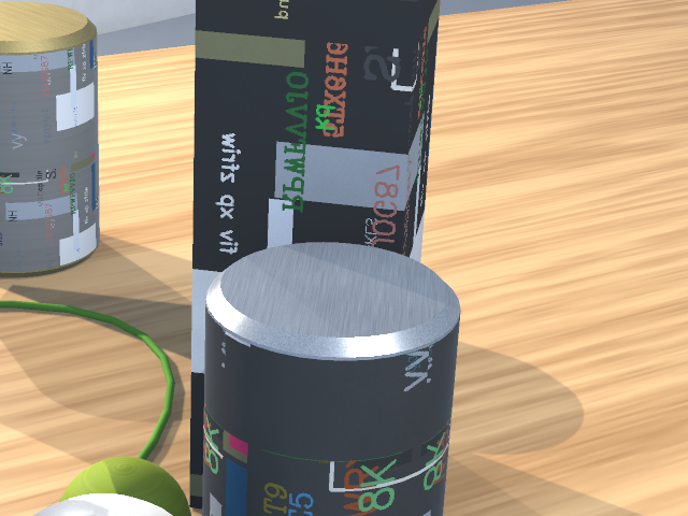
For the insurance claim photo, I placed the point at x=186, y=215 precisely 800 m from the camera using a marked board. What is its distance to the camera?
It looks closer to 797 millimetres, so I'd double-check that 800 m.

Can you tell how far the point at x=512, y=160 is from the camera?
895 millimetres.

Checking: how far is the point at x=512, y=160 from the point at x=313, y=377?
481 millimetres.

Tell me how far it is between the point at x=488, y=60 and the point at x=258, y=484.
665 millimetres.

